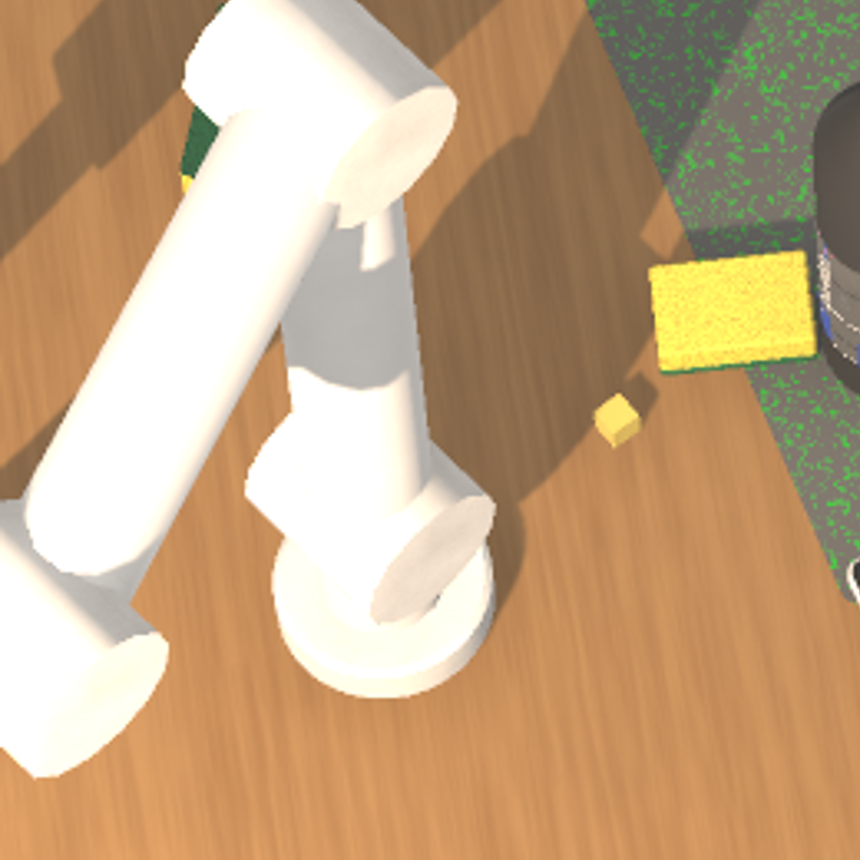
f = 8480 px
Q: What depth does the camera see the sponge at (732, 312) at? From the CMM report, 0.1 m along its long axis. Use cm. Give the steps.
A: Physical size = 10.0 cm (your figure)
Opposite edges: (655, 321), (812, 304)
Size in the image = √((812 − 655)² + (321 − 304)²) = 158 px
Depth = focal length × physical size ÷ size in the image = 8480 × 10.0 ÷ 158 = 536.7 cm
